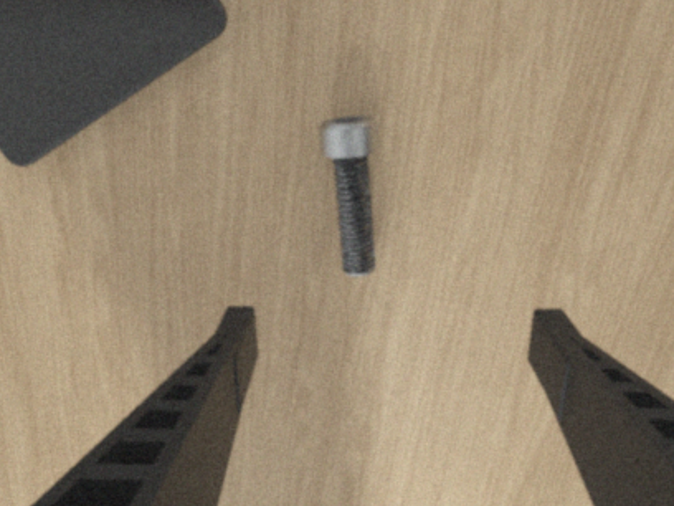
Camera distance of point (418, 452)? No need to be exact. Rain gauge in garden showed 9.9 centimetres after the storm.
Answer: 37 centimetres
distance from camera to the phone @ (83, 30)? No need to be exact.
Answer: 27 centimetres
